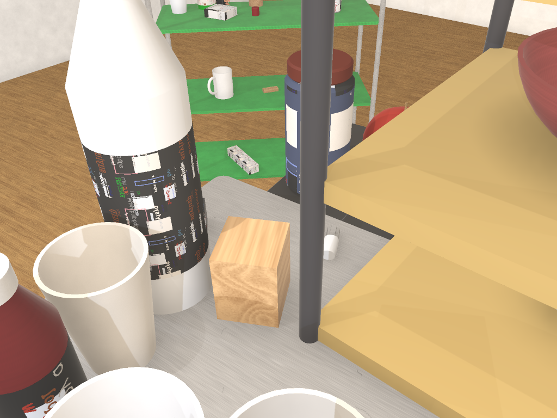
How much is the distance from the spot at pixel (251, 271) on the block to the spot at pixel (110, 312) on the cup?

~101 mm

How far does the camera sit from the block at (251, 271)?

~365 mm

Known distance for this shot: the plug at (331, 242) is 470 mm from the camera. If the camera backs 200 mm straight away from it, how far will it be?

670 mm

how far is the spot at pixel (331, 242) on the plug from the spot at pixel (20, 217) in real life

~1748 mm

